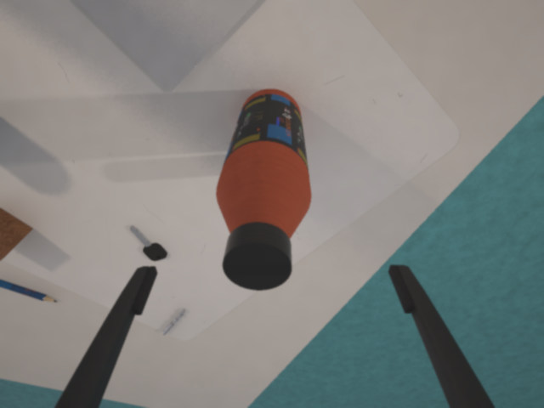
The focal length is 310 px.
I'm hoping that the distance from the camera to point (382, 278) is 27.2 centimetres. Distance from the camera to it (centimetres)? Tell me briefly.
About 172.8 centimetres from the camera.
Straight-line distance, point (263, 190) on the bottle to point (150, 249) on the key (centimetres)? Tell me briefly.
Straight line: 26.7 centimetres.
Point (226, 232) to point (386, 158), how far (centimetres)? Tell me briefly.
18.7 centimetres
